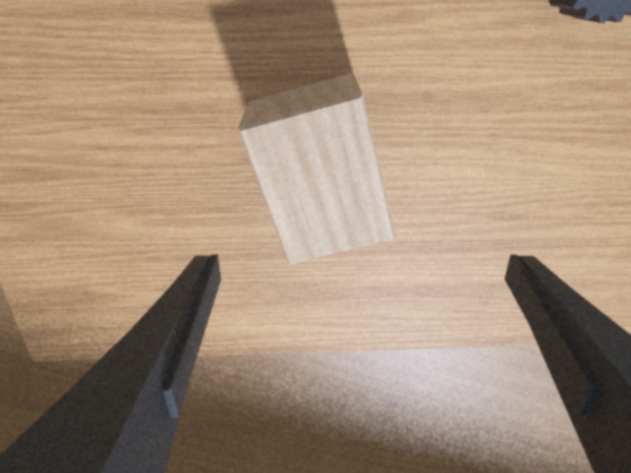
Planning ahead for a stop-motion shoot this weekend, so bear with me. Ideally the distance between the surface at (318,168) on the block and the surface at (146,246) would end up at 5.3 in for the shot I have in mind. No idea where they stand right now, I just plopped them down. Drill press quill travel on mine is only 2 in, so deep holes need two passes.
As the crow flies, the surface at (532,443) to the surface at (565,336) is 10.8 in.
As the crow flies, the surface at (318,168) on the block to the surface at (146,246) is 4.2 in.
